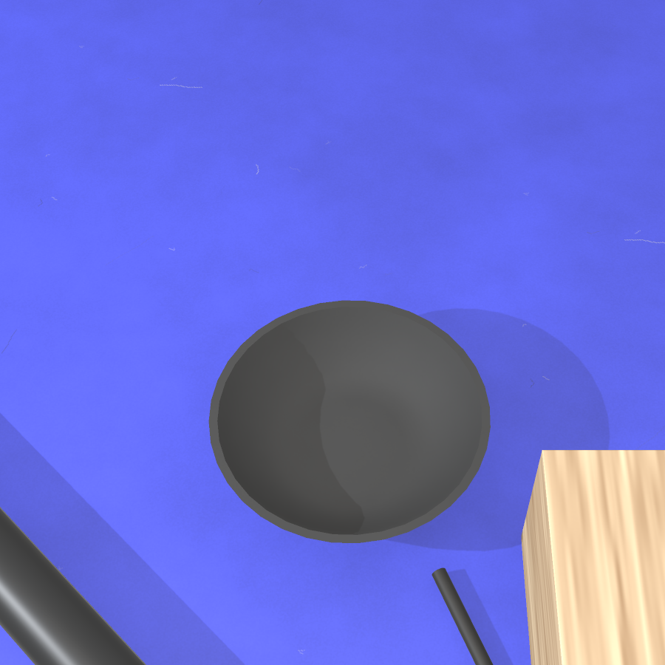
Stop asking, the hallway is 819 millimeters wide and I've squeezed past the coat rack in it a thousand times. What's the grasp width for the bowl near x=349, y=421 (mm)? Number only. 98
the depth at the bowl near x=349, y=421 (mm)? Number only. 455
